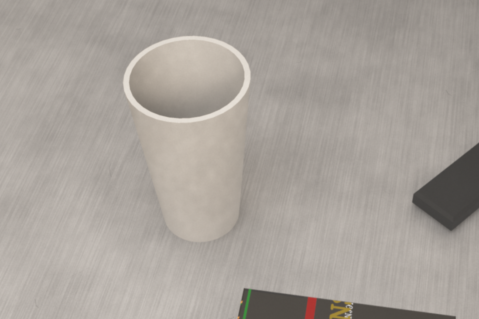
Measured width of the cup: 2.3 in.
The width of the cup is 2.3 in.
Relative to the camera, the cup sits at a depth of 17.7 in.
